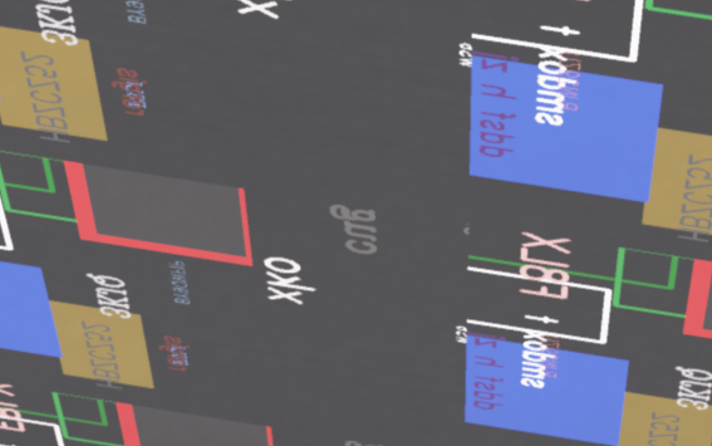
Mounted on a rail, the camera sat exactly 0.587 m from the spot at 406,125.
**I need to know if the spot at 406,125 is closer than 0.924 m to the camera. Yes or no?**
yes

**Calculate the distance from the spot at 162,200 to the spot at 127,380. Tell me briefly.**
It comes to 0.088 m.

